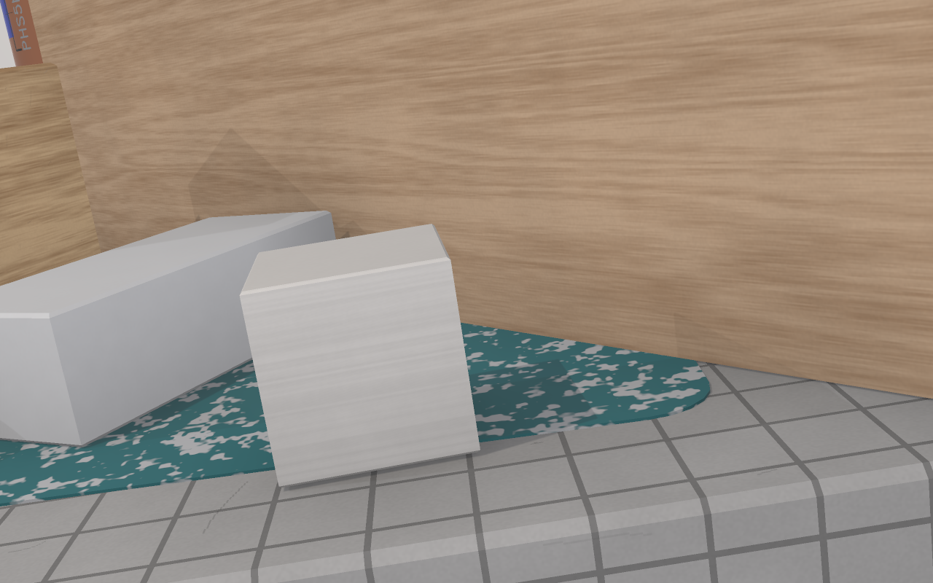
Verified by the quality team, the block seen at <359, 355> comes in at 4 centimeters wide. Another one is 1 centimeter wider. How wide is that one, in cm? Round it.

That comes to 5 centimeters.

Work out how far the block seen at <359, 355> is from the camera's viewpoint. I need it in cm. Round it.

The depth is 20 centimeters.

